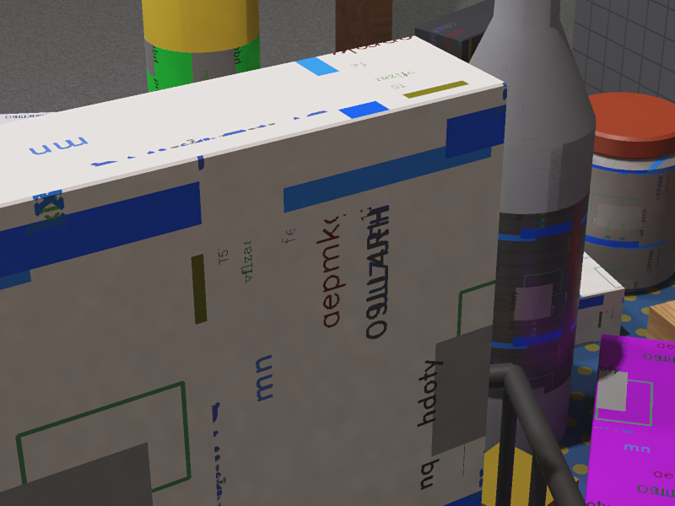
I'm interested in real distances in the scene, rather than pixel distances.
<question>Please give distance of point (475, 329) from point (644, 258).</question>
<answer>425 millimetres</answer>
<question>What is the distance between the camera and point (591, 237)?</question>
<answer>874 millimetres</answer>
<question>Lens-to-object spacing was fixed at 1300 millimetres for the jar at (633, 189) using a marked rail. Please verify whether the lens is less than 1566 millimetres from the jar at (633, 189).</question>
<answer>Yes</answer>
